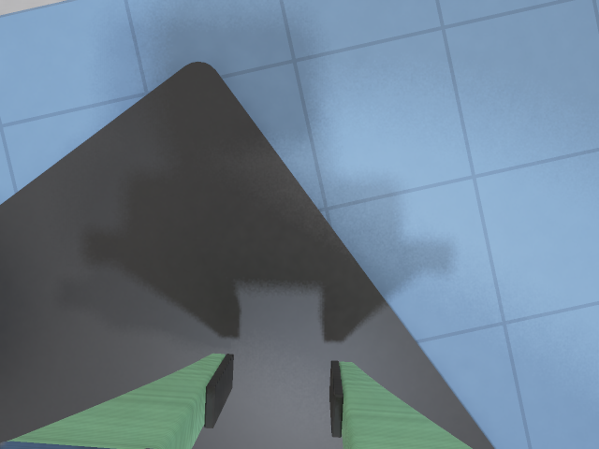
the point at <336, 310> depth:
166mm
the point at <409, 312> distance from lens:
168mm
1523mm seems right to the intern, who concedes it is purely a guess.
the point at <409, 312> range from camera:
168mm
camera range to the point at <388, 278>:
168mm
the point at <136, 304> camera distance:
166mm
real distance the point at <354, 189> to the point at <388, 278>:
36mm
